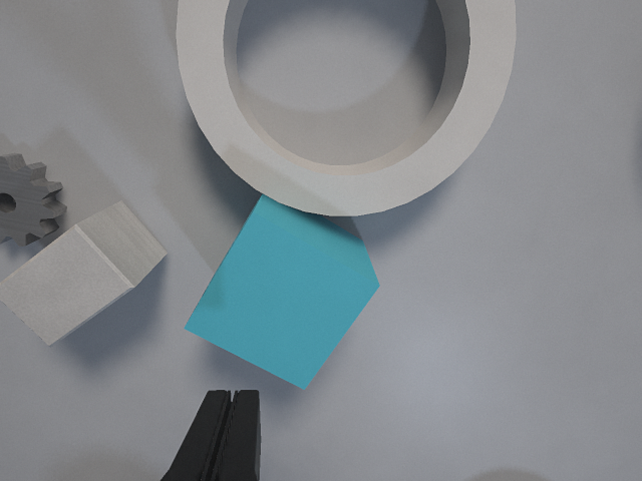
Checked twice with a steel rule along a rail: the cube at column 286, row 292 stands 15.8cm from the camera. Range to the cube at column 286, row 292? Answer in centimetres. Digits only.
15.8
